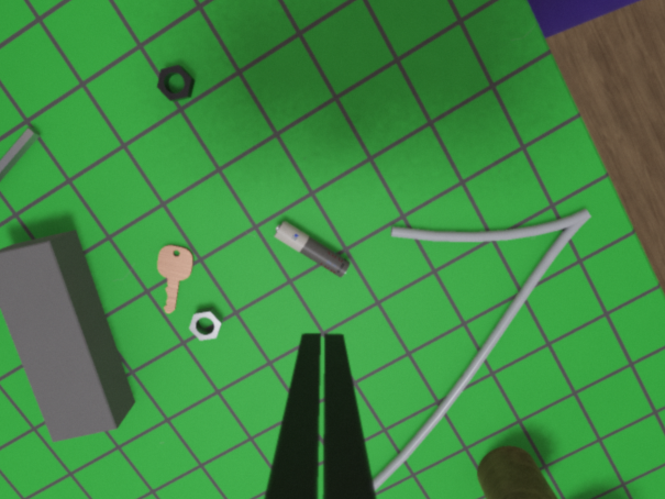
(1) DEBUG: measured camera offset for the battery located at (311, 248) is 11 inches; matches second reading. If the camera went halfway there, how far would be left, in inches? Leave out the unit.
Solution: 5.5
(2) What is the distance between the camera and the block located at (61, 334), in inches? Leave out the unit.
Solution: 10.6
